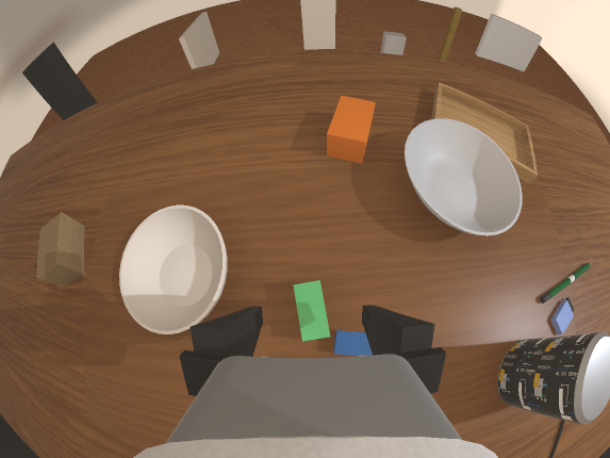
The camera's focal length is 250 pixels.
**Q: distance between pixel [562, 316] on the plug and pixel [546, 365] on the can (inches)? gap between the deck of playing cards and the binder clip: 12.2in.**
Roughly 4.9in in a straight line.

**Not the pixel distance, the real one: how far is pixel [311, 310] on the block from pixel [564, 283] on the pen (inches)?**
My estimate is 12.3in.

